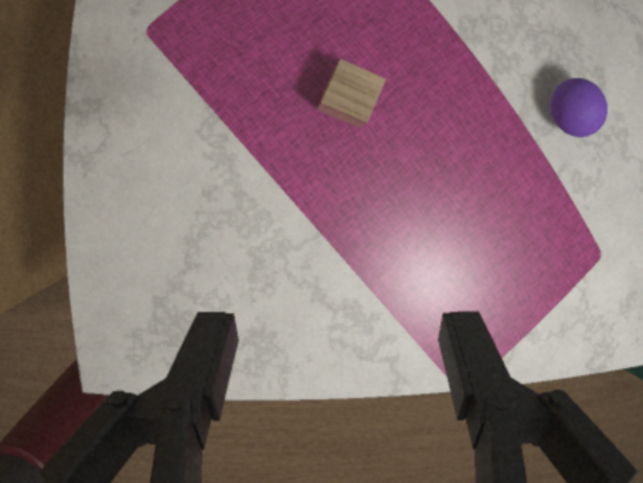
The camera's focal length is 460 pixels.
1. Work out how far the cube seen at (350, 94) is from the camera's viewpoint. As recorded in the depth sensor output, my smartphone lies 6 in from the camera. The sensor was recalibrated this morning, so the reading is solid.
Its depth is about 13 in.
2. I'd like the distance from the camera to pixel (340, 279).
16 in, roughly.
